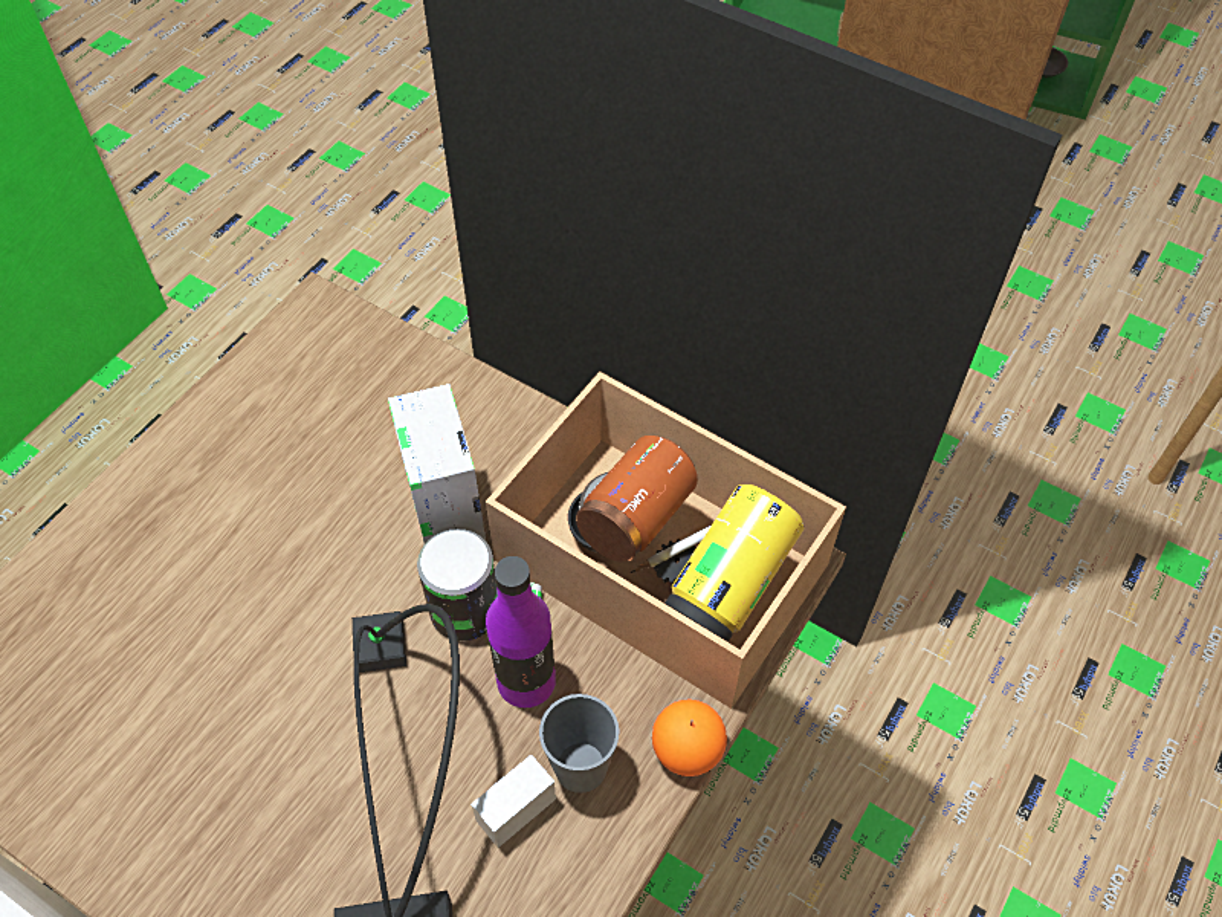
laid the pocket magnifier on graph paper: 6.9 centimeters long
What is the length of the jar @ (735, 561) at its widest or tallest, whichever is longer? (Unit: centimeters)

14.2 cm

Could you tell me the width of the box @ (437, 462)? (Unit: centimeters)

6.3 cm

